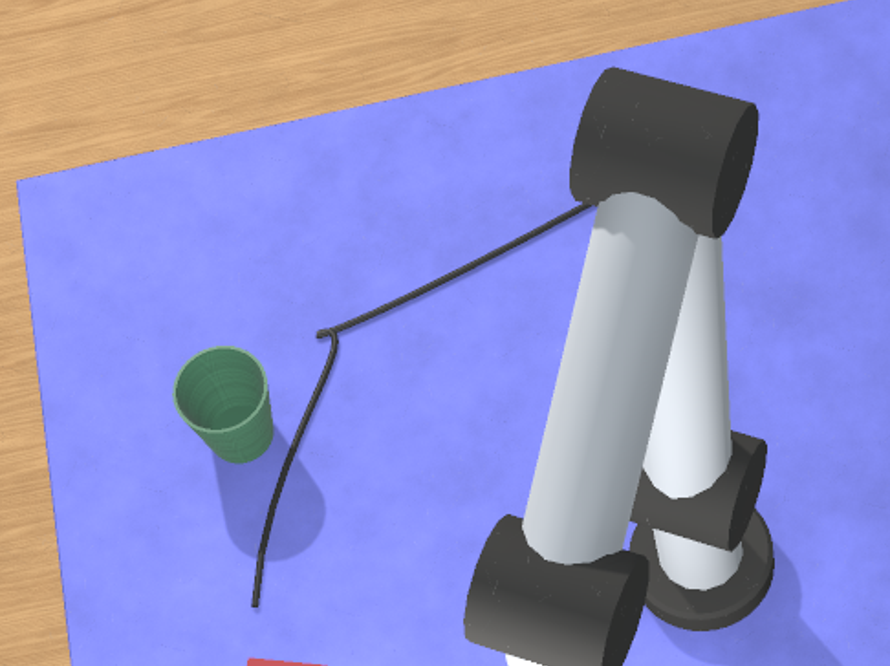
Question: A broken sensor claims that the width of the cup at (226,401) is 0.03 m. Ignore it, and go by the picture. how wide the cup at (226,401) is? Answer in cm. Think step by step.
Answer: Depth ≈ 266.5 cm
Endpoints: (191, 357), (270, 443)
Size in the image = √((270 - 191)² + (443 - 357)²) = 117 px
Focal length ≈ 3010 px
Real size = depth × size in the image / focal length = 266.5 × 117 / 3010 = 10.4 cm
